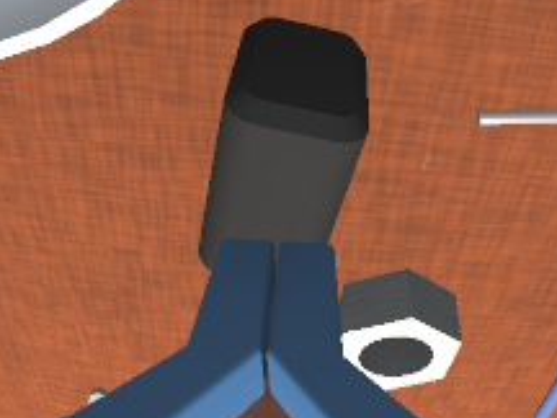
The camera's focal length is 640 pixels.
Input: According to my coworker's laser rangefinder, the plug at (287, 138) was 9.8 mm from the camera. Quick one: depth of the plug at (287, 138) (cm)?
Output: That 9.8 mm doesn't fit this picture. I'd estimate 9.8 cm.
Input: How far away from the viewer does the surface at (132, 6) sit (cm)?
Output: The surface at (132, 6) sits about 12.2 cm away.
